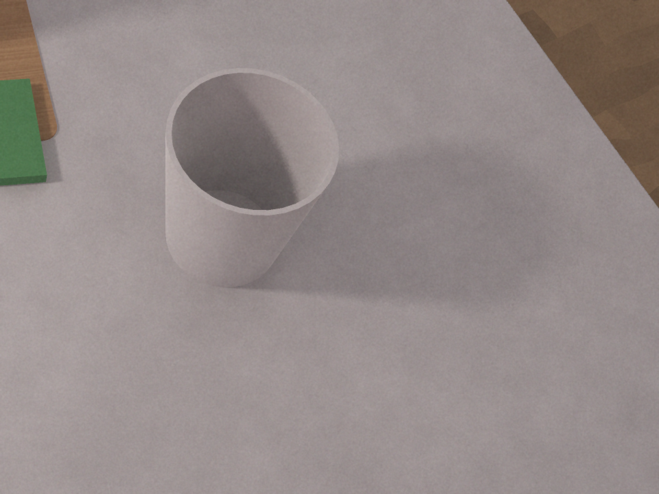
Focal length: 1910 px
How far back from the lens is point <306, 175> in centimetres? 101 centimetres
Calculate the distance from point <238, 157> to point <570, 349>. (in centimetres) 21.3 centimetres
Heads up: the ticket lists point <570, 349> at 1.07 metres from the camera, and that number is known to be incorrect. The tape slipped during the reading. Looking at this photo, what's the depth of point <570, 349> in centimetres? 106.1 centimetres
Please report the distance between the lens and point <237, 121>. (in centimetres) 101.7 centimetres
